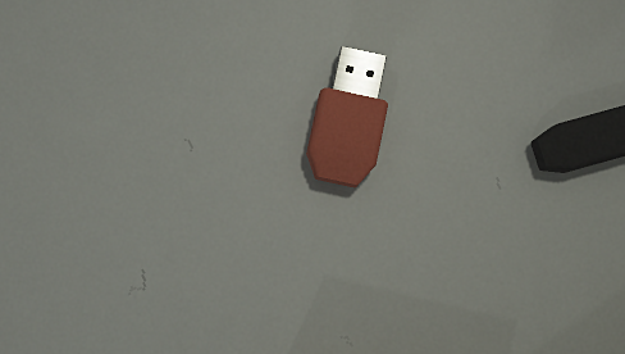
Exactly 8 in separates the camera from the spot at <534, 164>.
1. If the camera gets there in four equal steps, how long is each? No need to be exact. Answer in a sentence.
Going by the figure you gave, it's 2 in.
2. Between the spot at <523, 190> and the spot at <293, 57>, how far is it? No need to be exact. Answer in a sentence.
I get 3 in.
